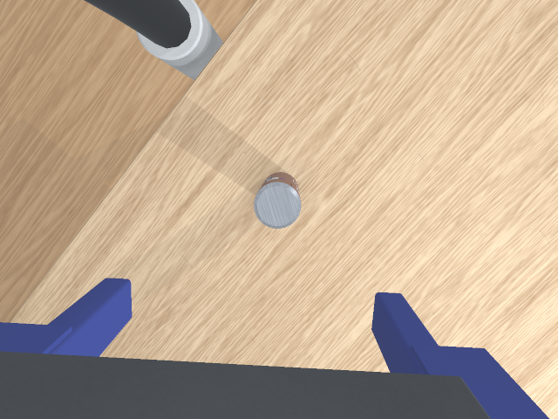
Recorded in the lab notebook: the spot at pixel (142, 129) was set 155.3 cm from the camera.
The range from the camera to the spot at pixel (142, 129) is 155.3 cm.
